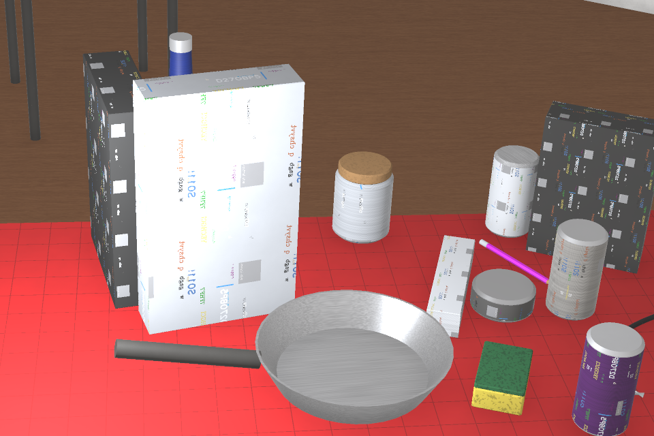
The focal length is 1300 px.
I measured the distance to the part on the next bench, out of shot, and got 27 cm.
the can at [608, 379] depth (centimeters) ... 147
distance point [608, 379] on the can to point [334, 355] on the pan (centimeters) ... 34
